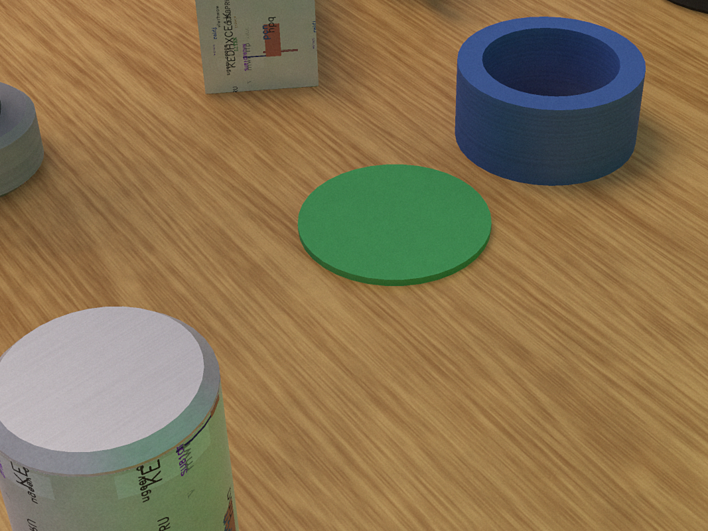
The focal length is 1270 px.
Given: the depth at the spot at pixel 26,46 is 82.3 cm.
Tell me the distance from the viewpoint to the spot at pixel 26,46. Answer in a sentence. The camera sees the spot at pixel 26,46 at a depth of 82.3 cm.
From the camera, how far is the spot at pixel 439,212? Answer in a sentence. The spot at pixel 439,212 sits 66.5 cm from the camera.
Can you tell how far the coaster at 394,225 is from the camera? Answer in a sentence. The z-distance from the camera to the coaster at 394,225 is 65.7 cm.
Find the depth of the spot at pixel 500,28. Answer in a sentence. Along the camera's viewing axis, the spot at pixel 500,28 is 72.9 cm out.
